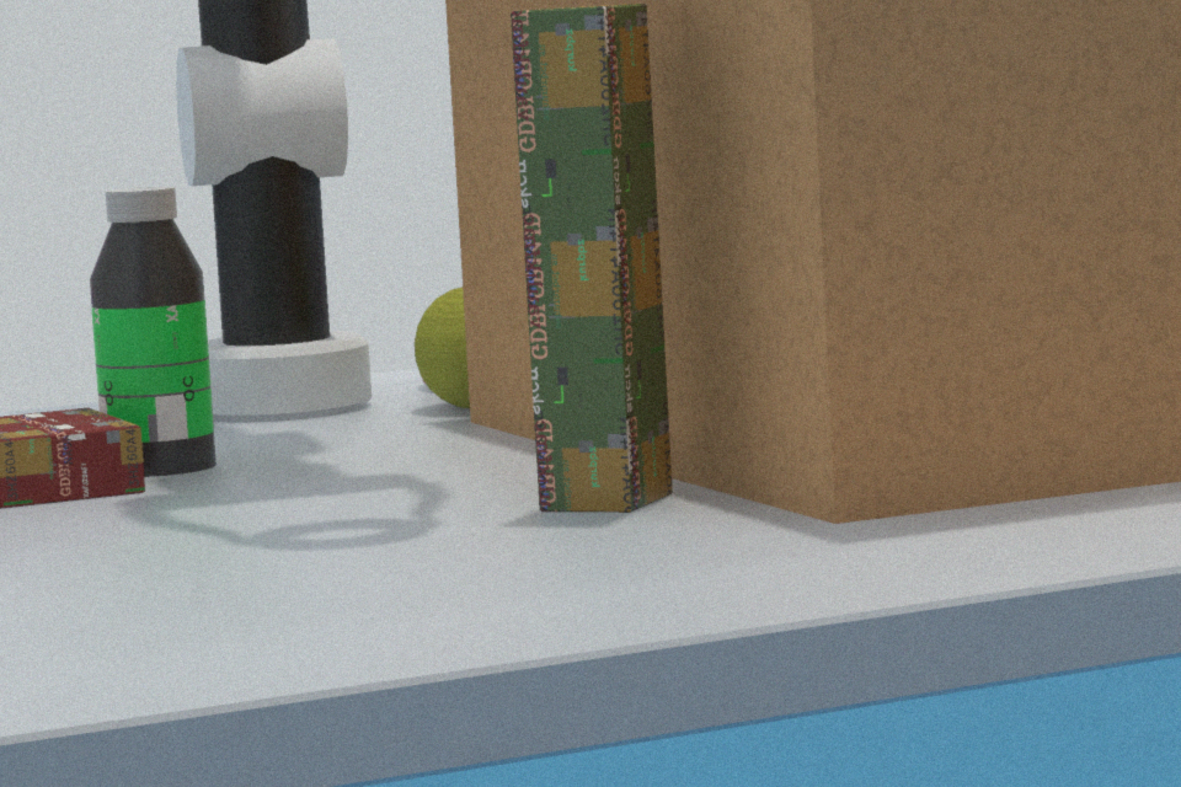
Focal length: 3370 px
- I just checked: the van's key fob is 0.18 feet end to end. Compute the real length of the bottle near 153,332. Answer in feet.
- 0.4 feet.
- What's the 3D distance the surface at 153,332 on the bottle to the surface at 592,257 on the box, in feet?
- 0.8 feet.
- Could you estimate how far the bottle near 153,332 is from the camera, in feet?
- 4.7 feet.
